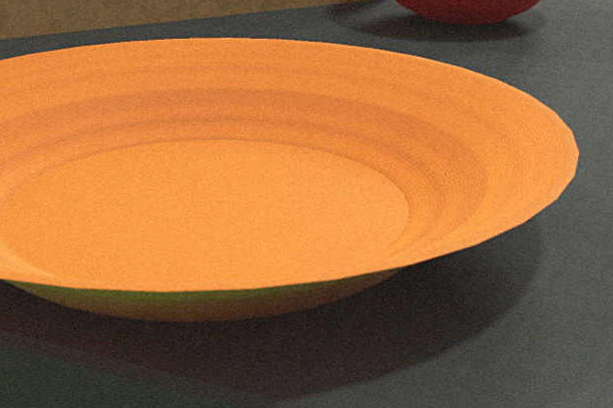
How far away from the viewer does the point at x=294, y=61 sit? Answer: About 333 mm from the camera.
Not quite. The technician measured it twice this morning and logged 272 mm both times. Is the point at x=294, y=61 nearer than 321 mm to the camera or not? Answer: Yes.
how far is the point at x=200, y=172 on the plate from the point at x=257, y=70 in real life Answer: Straight line: 40 mm.
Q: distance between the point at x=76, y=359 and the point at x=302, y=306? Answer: Straight line: 35 mm.
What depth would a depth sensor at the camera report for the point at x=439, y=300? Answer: That's 197 mm.
